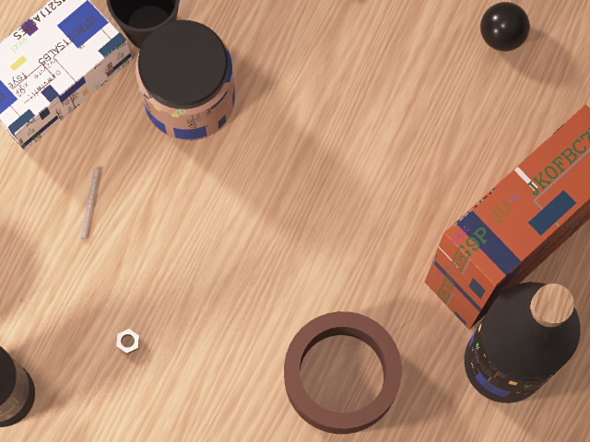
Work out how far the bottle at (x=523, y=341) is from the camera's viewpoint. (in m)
1.4 meters

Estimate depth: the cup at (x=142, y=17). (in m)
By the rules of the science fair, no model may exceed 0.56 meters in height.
1.69 meters

